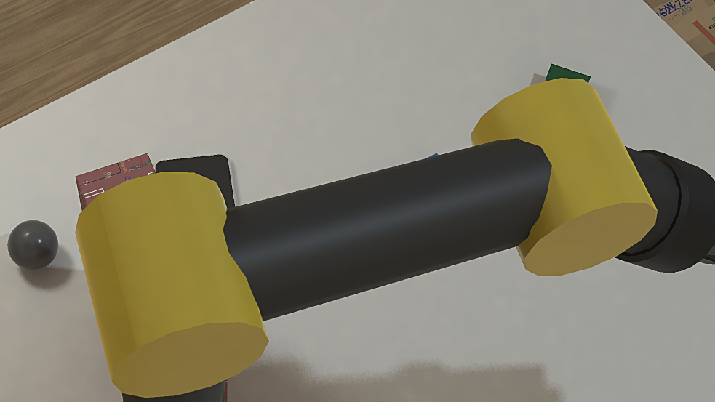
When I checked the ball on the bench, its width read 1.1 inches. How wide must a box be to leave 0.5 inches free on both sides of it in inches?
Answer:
2.1 inches
